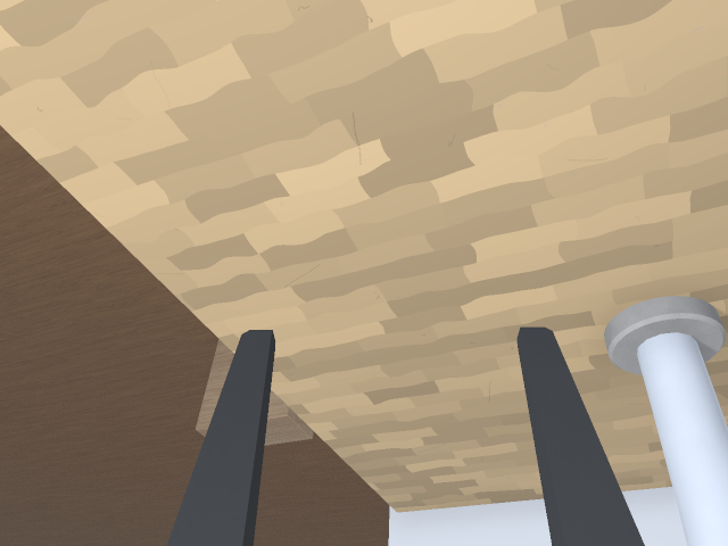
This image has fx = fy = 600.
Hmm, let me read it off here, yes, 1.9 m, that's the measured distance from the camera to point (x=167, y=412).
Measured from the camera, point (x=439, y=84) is 0.25 m away.
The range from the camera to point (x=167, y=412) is 1.9 m.
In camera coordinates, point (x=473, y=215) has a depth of 0.304 m.
